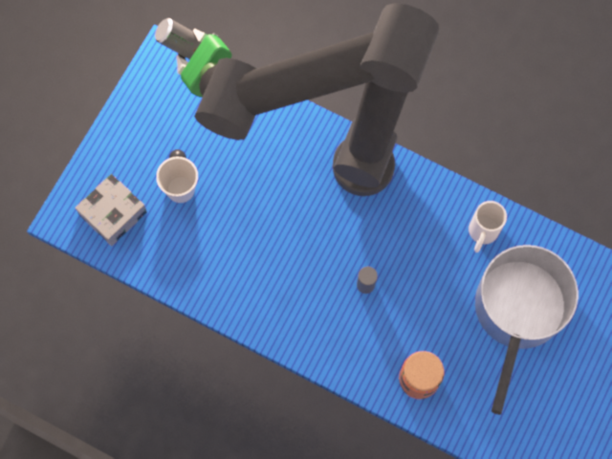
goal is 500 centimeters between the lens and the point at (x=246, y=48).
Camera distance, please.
370 centimeters
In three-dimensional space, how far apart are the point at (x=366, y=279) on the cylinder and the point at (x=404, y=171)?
29 centimeters
